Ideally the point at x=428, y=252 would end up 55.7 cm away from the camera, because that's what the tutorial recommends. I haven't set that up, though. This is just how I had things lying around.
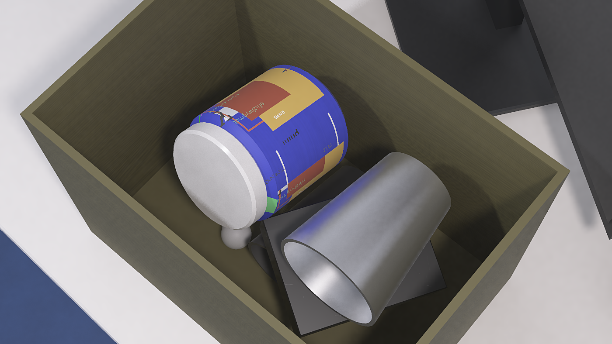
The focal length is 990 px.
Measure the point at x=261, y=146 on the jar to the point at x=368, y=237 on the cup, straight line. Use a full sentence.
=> Measured in 3D, the distance from the point at x=261, y=146 on the jar to the point at x=368, y=237 on the cup is 9.6 cm.
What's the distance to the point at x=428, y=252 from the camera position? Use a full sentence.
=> The z-distance from the camera to the point at x=428, y=252 is 72 cm.
